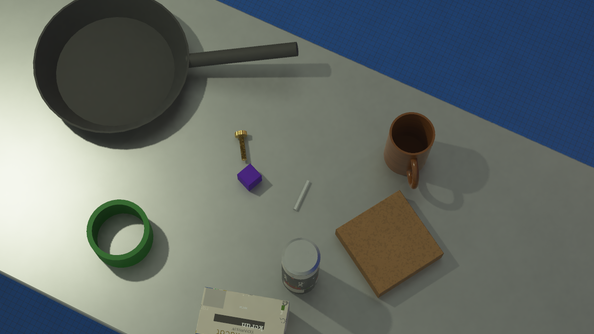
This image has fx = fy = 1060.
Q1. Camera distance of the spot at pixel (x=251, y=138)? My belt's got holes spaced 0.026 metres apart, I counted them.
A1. 1.64 metres

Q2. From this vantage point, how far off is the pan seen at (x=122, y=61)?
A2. 1.67 metres

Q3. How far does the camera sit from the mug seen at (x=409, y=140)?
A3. 1.63 metres

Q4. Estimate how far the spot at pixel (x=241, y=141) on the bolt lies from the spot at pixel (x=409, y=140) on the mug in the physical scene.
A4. 0.26 metres

